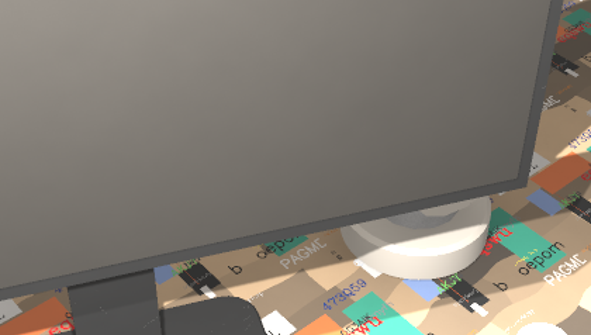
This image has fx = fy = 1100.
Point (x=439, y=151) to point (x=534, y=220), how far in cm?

27 cm.

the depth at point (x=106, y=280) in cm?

69.5 cm.

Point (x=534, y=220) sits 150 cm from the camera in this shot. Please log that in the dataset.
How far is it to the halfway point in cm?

75 cm.

